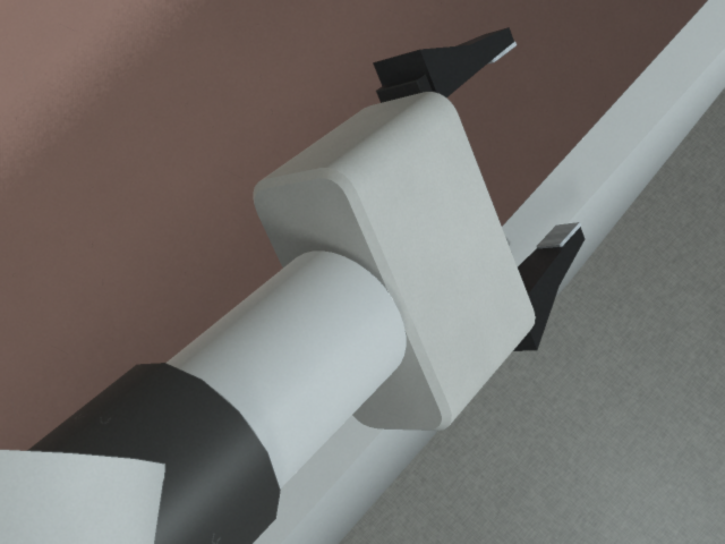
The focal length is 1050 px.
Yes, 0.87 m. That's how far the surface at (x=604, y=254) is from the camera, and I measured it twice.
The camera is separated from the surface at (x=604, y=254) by 0.87 m.
